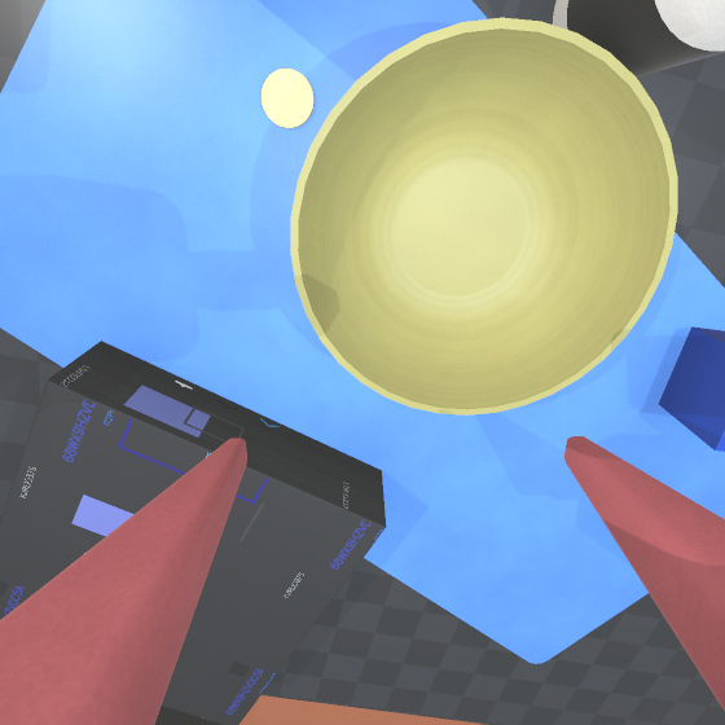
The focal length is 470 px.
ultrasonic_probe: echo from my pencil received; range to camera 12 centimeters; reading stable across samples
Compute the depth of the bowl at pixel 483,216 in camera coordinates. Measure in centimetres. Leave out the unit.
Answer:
21.9
